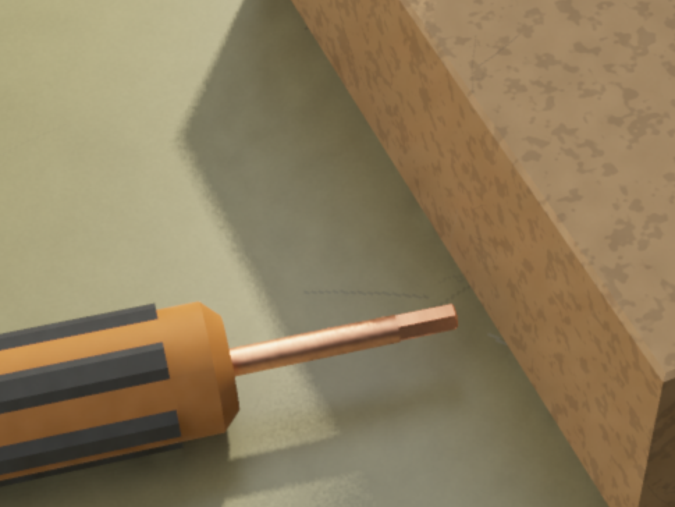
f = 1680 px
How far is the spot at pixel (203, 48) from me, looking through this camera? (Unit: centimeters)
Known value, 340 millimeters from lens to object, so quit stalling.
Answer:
34 centimeters
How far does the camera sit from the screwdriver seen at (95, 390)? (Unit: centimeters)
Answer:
approximately 26.2 centimeters
